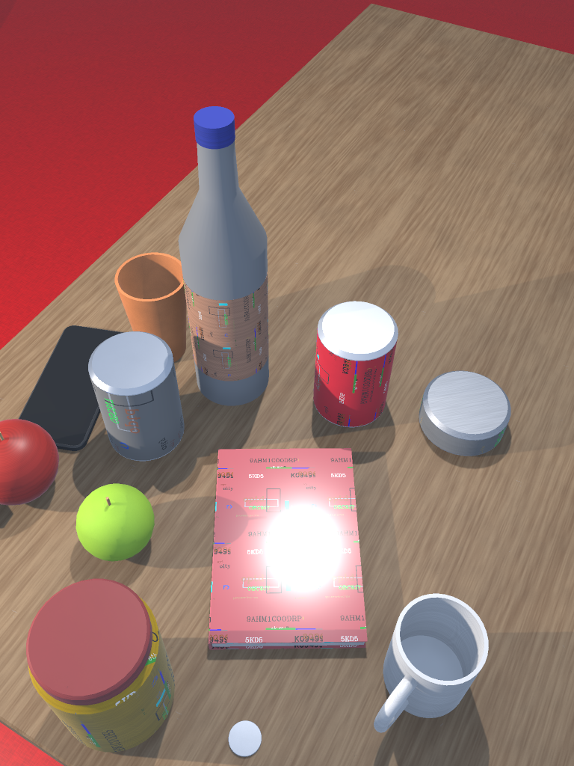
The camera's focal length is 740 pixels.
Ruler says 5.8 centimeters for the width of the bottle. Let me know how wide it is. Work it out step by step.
True size: about 5.8 cm (as stated)
No estimate is needed, so the answer is 5.8 cm.
